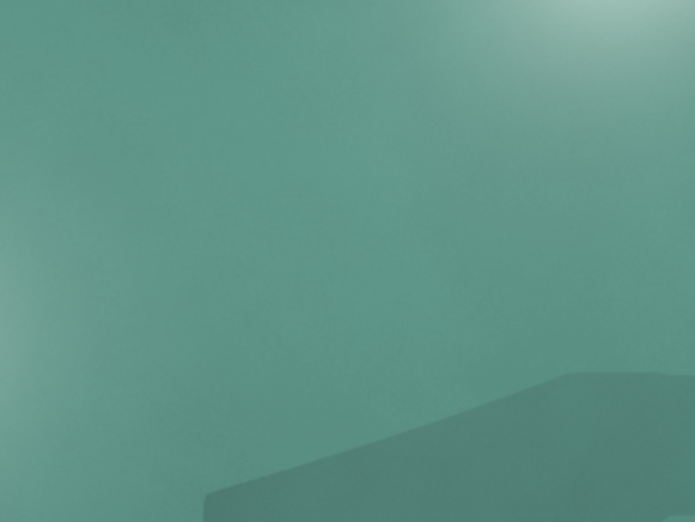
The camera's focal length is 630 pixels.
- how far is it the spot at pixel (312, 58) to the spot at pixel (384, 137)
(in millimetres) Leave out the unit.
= 20
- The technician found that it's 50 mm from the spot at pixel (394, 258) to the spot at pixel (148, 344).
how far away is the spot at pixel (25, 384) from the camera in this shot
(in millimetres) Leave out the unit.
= 122
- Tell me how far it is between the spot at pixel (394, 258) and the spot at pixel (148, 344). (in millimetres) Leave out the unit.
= 50
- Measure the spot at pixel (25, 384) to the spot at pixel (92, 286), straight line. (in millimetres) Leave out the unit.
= 24
